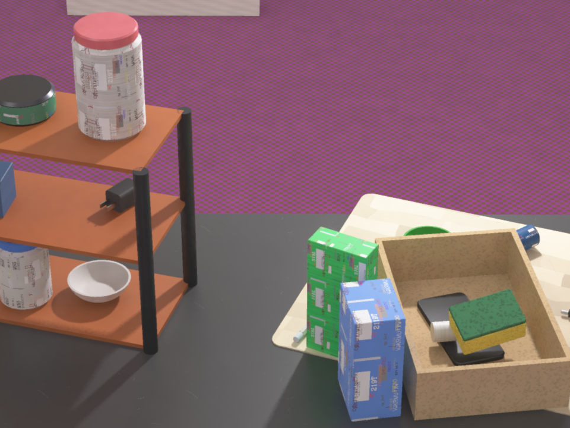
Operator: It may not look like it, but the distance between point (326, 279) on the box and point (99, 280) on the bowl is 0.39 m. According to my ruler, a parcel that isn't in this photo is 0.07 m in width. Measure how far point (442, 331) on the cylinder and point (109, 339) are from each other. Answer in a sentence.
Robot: It comes to 0.47 m.
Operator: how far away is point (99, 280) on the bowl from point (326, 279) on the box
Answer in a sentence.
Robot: That's given as 0.39 m.
